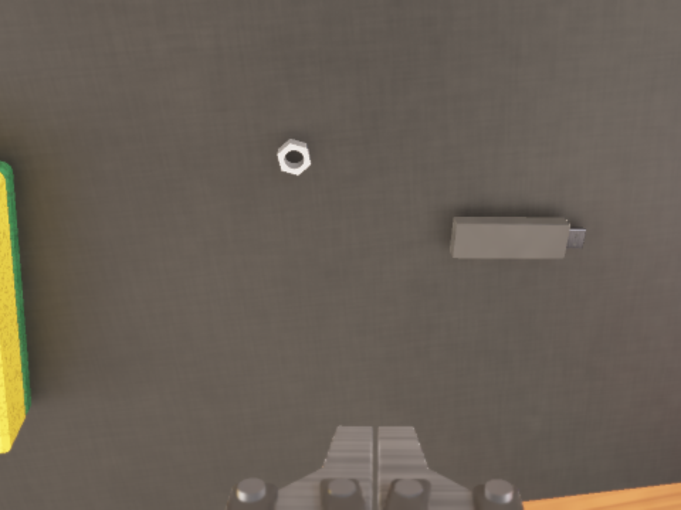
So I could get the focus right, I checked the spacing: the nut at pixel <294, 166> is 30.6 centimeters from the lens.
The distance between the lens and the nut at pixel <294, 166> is 30.6 centimeters.
